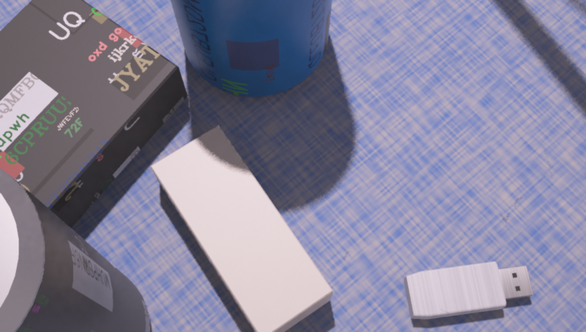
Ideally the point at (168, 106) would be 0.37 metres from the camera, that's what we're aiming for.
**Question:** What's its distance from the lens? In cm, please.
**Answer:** 30.1

